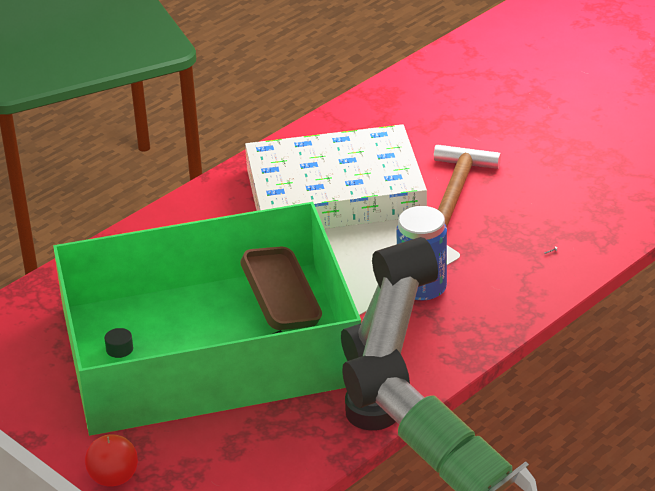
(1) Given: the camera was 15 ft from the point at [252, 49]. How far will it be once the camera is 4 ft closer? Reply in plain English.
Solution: Going by the figure you gave, it's 11 ft.
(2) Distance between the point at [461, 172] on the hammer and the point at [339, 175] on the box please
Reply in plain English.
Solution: I get 0.7 ft.
